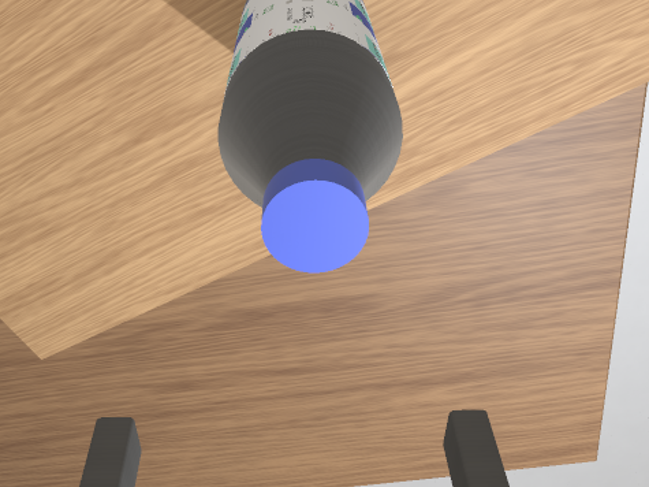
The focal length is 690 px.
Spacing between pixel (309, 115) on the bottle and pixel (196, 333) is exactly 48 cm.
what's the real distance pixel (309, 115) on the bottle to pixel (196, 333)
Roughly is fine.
It comes to 48 cm.
